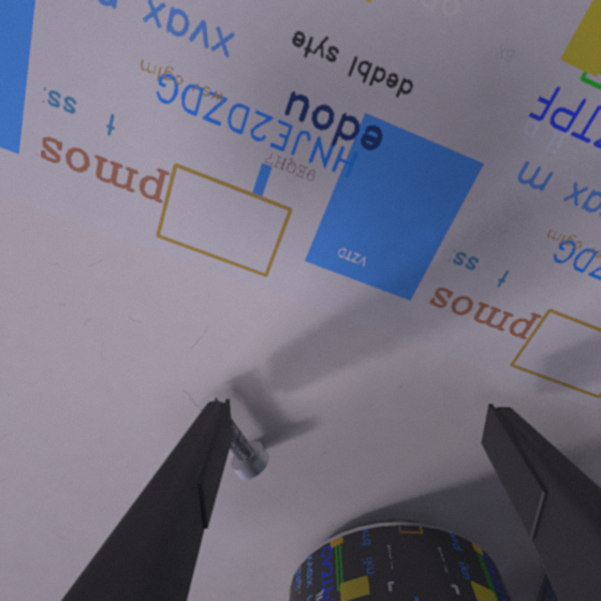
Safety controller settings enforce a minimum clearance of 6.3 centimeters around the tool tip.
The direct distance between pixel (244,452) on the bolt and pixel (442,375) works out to 5.4 centimeters.
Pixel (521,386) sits 10.7 centimeters from the camera.
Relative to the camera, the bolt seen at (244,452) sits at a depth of 10.9 centimeters.
